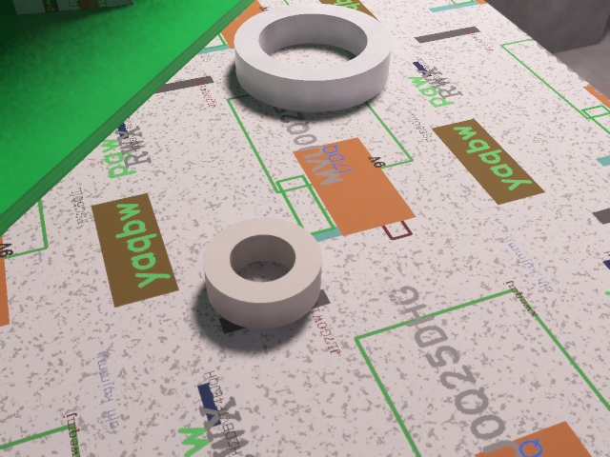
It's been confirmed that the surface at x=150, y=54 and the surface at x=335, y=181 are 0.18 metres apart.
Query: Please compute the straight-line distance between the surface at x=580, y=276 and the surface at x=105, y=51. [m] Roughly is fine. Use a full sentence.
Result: In the real scene, the surface at x=580, y=276 and the surface at x=105, y=51 are separated by 0.35 metres, point to point.
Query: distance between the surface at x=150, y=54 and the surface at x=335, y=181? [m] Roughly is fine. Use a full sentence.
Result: Measured point to point, the surface at x=150, y=54 and the surface at x=335, y=181 are 0.18 metres apart.
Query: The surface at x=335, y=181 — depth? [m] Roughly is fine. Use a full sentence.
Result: The camera sees the surface at x=335, y=181 at a depth of 0.4 metres.
